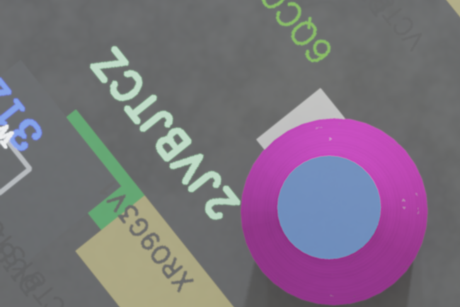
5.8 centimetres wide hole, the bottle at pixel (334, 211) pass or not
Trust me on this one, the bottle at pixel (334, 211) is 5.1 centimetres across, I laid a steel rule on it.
yes

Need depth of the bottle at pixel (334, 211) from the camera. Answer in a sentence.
The camera is 36.7 centimetres from the bottle at pixel (334, 211).

